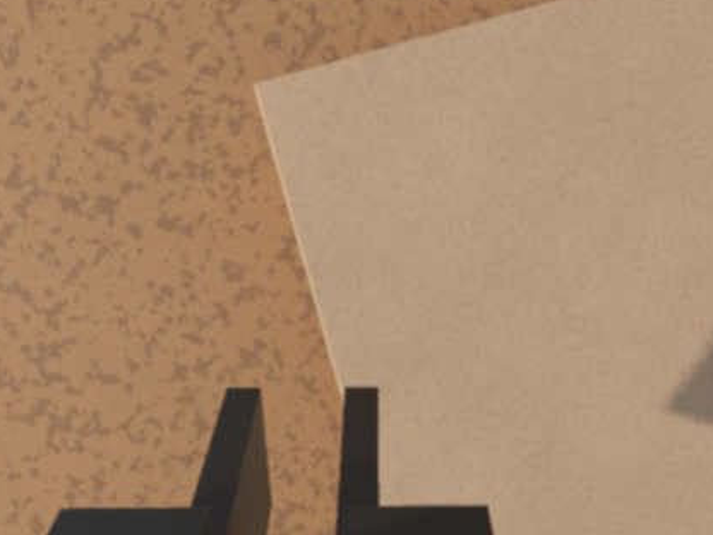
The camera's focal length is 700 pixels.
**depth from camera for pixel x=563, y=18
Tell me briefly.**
Around 15.7 cm.

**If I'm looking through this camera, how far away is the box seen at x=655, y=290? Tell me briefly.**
Looks like 16 cm.

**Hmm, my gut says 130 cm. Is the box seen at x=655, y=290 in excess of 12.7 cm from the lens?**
yes

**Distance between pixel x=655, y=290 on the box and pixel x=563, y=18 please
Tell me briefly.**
approx 6.6 cm

